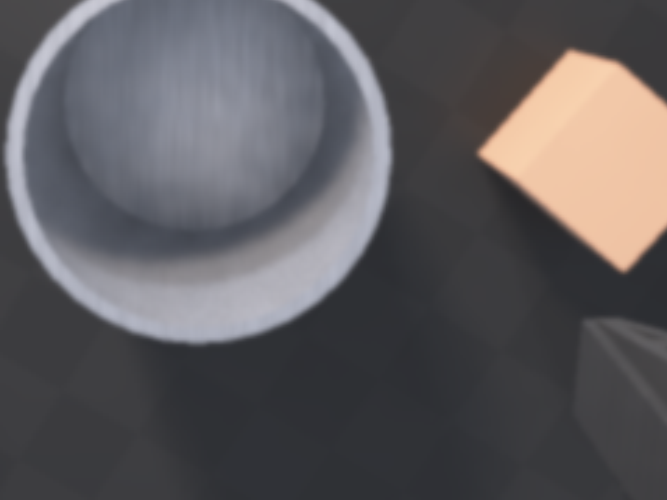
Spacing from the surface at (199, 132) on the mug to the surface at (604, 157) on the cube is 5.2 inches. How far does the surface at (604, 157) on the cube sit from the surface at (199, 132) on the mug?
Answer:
5.2 inches
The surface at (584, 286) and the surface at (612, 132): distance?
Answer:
3.1 inches
